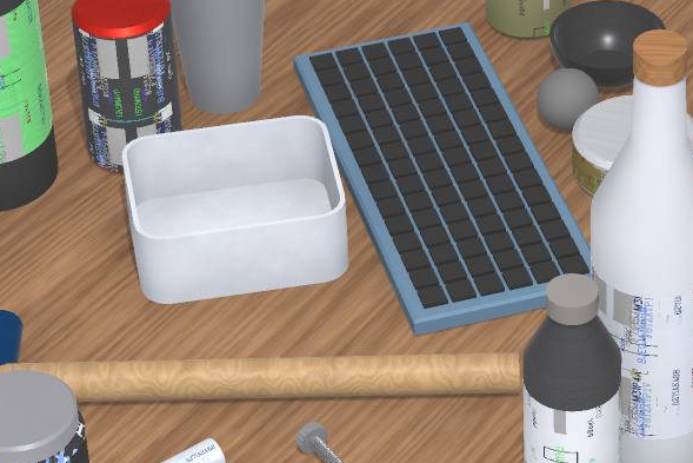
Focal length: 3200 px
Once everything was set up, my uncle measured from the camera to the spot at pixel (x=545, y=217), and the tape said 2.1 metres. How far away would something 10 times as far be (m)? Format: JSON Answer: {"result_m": 21}
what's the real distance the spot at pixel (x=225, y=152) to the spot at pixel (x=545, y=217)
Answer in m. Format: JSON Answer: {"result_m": 0.2}
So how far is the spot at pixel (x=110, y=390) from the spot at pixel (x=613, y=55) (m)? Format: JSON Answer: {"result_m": 0.5}
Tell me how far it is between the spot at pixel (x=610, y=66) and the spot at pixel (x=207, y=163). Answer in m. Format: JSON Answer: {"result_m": 0.3}
